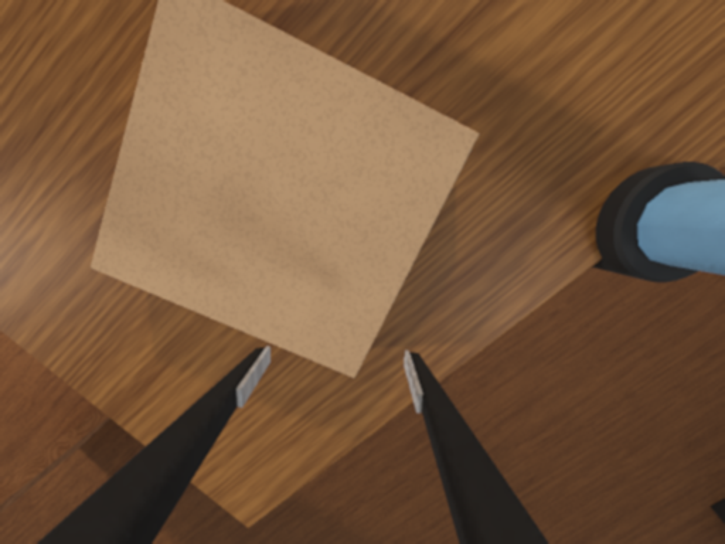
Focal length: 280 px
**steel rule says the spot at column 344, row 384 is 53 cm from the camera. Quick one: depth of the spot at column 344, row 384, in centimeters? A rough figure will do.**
53 cm.

